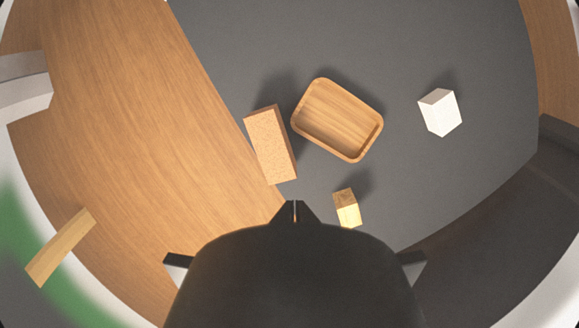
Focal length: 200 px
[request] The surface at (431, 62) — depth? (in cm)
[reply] Its depth is about 28.5 cm.
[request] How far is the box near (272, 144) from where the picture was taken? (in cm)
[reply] It's roughly 29.8 cm from the lens.
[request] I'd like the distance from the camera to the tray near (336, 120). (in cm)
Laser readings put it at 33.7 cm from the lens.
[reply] That's 33.7 cm.
